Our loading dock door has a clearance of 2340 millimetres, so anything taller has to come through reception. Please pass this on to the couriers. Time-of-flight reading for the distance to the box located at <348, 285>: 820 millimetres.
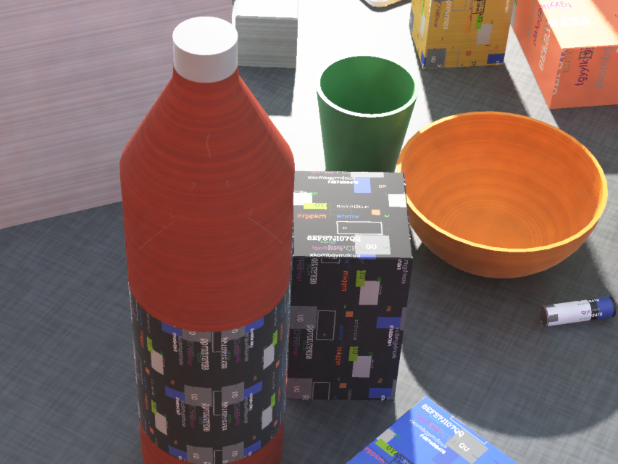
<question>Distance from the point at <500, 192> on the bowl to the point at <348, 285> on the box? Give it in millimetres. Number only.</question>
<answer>262</answer>
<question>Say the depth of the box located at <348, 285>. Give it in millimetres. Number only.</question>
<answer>820</answer>
